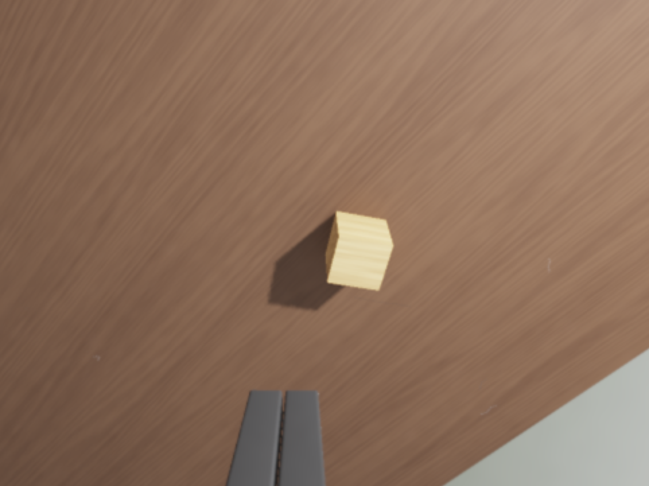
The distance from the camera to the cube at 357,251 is 25.3 cm.
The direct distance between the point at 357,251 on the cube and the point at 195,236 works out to 8.3 cm.
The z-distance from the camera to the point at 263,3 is 22.3 cm.
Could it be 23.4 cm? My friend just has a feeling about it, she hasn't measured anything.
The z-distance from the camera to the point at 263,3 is 22.3 cm.
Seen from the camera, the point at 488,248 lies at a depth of 28.5 cm.
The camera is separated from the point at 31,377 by 31.8 cm.
